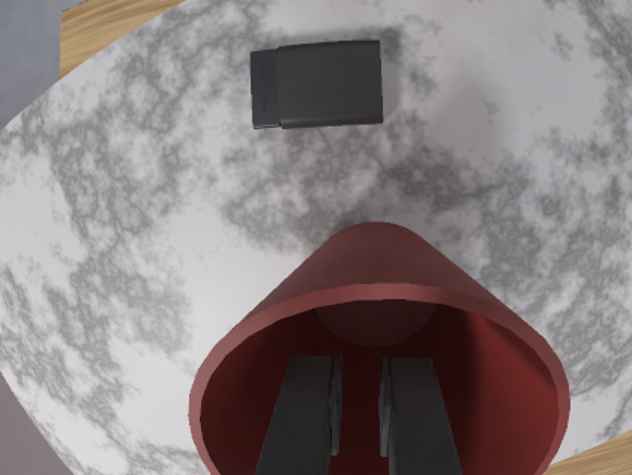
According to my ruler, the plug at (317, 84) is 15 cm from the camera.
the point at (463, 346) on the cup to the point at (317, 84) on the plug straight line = 13 cm
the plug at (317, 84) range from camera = 15 cm
